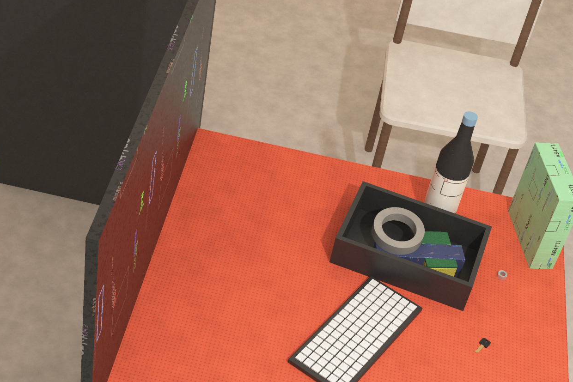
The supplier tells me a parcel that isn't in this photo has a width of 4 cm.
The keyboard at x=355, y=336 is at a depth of 219 cm.
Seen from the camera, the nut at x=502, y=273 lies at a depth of 240 cm.
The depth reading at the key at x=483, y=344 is 224 cm.
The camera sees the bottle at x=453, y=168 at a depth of 236 cm.
